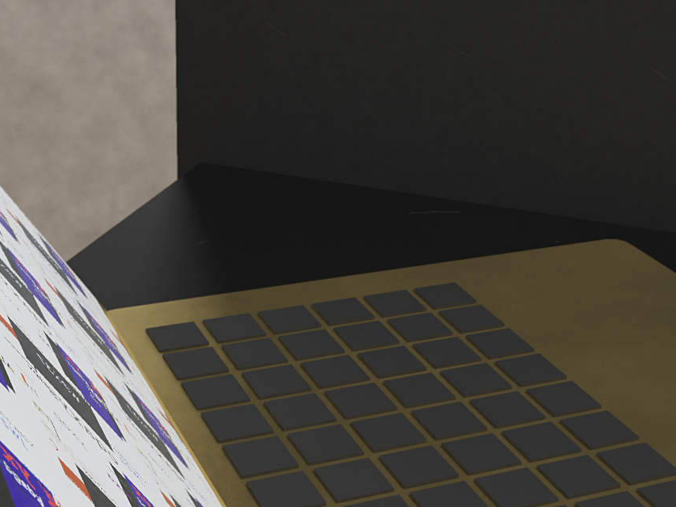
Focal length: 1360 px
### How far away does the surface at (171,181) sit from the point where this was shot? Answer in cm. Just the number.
245.4

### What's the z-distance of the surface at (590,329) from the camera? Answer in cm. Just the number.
44.6

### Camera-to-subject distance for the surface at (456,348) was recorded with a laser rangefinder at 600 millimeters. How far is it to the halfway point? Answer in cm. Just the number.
30

